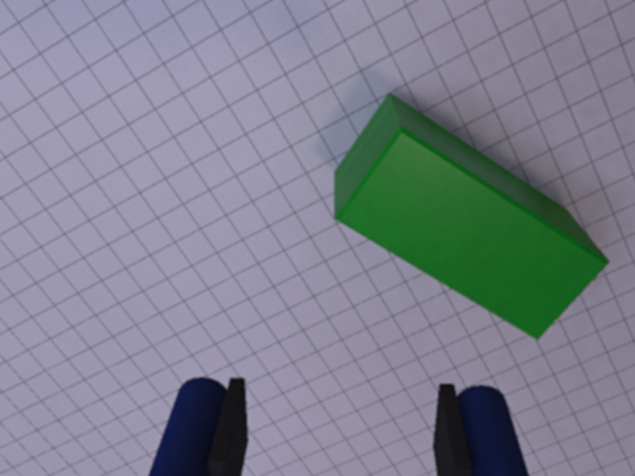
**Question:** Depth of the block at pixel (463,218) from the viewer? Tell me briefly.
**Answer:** Roughly 21.4 centimetres.

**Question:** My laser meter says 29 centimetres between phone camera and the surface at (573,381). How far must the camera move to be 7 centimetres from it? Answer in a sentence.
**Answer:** Going by the figure you gave, it's 22 centimetres.

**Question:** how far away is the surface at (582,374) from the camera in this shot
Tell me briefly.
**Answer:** 28.8 centimetres.

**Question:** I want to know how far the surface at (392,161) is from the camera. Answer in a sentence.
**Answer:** The camera is 20.2 centimetres from the surface at (392,161).

